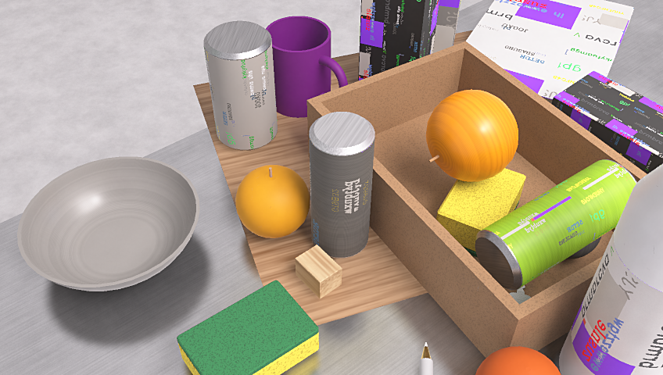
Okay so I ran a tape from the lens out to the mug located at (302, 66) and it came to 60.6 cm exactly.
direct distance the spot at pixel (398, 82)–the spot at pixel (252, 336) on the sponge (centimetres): 26.6
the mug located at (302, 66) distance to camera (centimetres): 60.6
